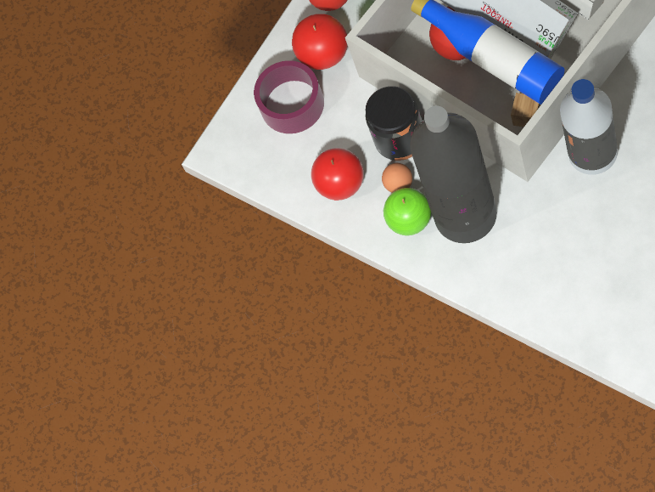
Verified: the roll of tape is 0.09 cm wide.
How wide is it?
It looks closer to 0.09m, so I'd double-check that 0.09 cm.
